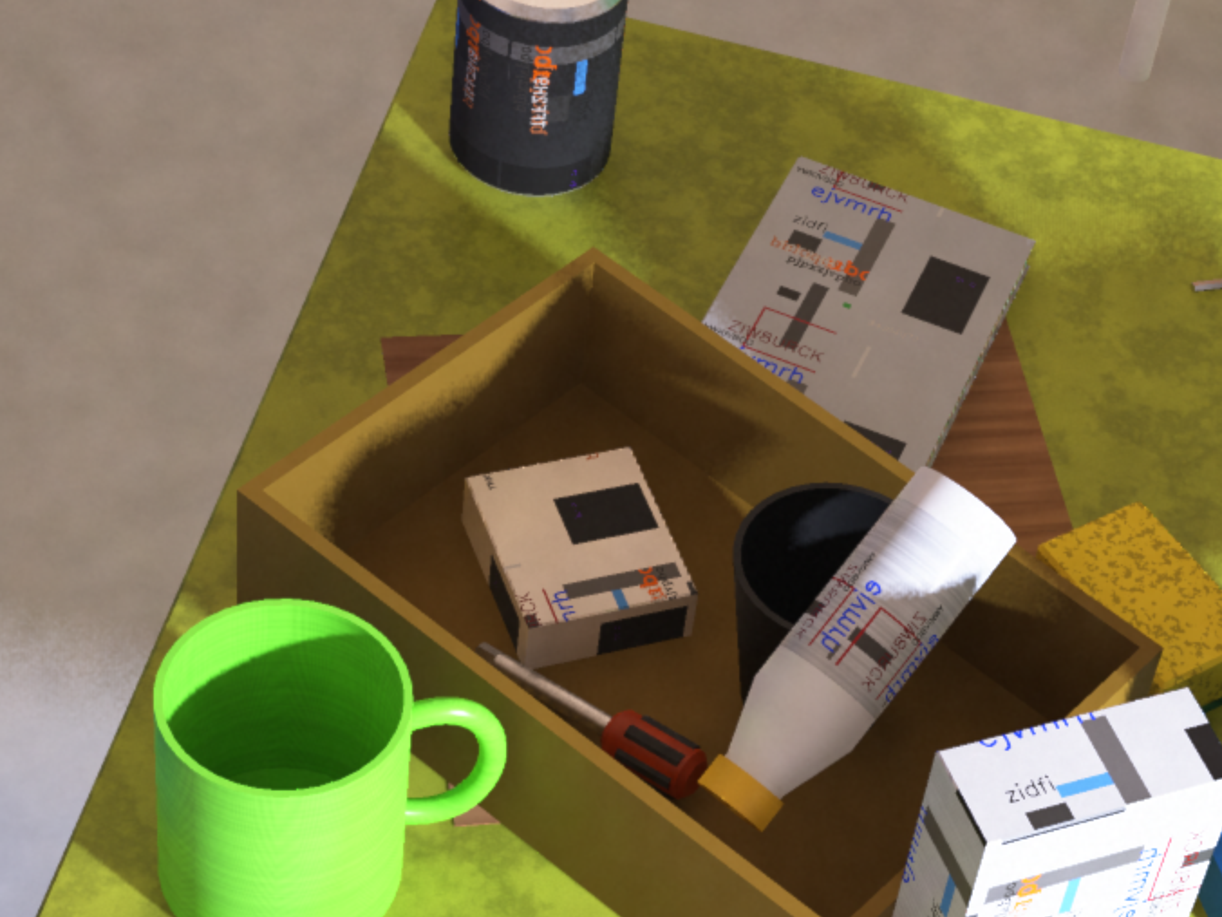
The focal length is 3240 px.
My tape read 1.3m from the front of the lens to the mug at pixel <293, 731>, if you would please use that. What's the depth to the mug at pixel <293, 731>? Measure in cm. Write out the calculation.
Depth ≈ 130.0 cm, as given
So the depth is 130.0 cm.
